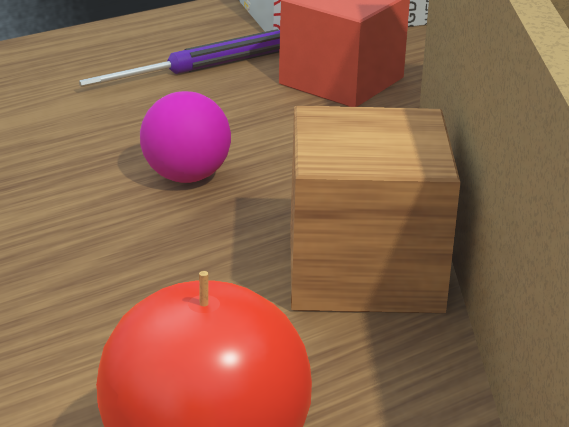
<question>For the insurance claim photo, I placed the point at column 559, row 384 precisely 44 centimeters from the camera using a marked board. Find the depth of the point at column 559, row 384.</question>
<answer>44 centimeters</answer>
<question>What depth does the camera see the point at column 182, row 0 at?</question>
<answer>Approx. 324 centimeters</answer>
